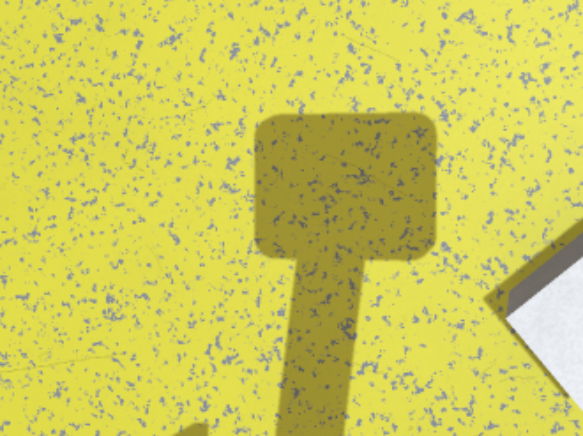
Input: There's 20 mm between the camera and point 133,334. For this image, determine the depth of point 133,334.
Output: That 20 mm doesn't fit this picture. I'd estimate 19.7 centimeters.
